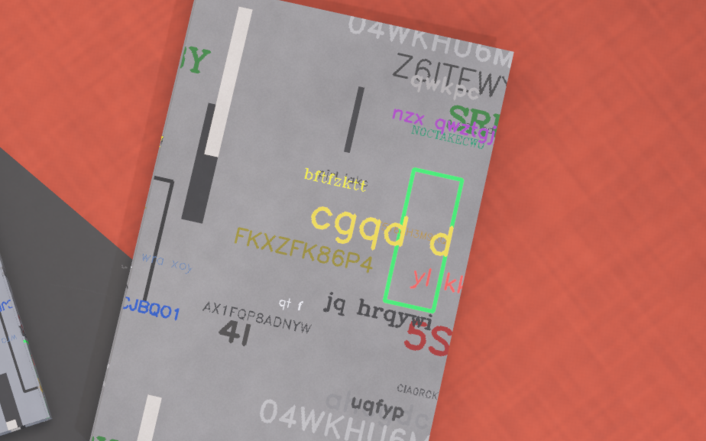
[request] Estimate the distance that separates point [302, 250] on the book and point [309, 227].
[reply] 1 cm.
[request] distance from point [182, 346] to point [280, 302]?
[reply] 5 cm.
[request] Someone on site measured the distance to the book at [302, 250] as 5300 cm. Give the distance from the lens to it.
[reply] I think there's been a mix-up: it looks like 122 cm, not 5300 cm.
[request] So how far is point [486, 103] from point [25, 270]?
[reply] 22 cm.
